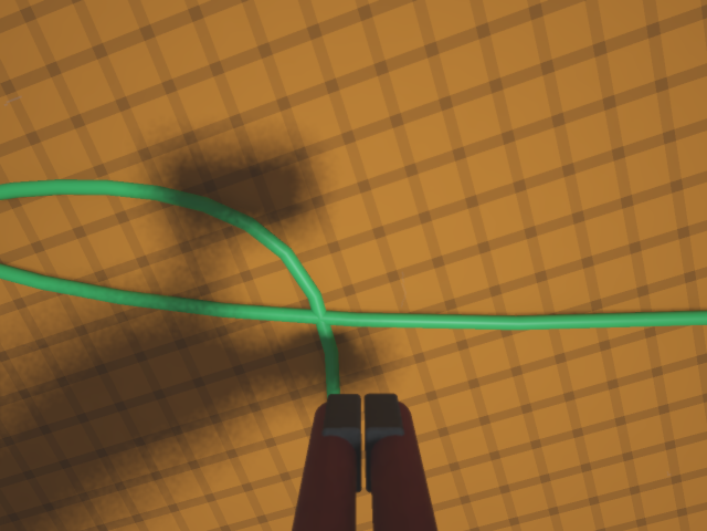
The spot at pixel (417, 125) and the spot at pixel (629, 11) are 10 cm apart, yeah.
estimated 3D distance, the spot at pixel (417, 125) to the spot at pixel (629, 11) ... 10 cm
